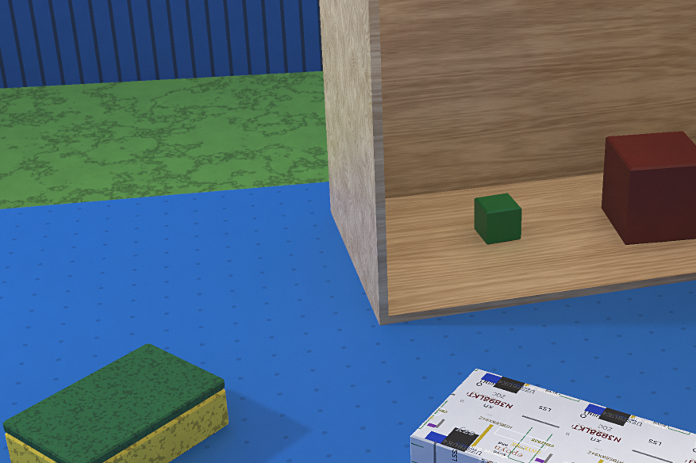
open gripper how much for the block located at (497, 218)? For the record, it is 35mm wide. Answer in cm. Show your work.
Physical span = 3.5 cm (your figure)
There's nothing to calculate: the width is 3.5 cm.
